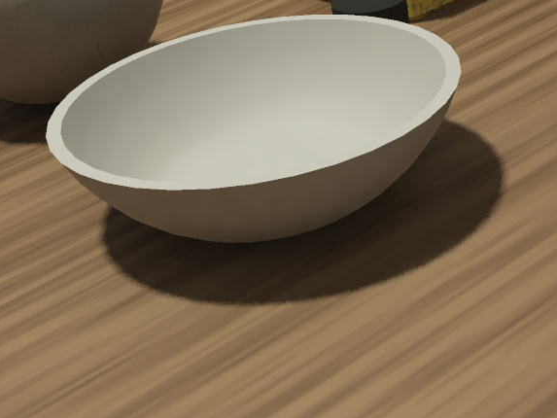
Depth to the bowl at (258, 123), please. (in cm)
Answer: ~28.7 centimetres.
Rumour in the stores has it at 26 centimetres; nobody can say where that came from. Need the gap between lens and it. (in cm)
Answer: ~28.7 centimetres.
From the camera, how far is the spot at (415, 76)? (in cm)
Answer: ~26.6 centimetres.
